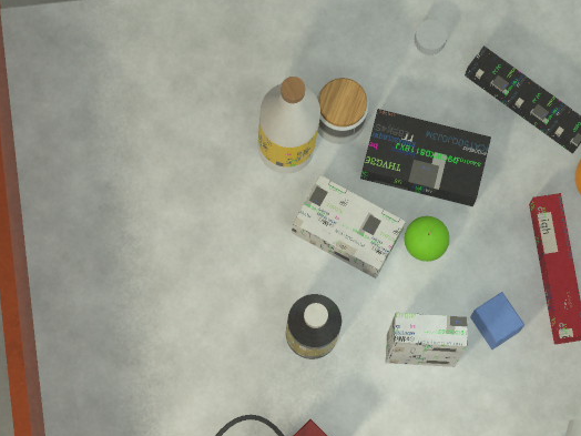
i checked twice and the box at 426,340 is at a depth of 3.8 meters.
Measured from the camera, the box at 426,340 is 3.8 meters away.
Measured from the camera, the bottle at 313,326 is 3.8 meters away.
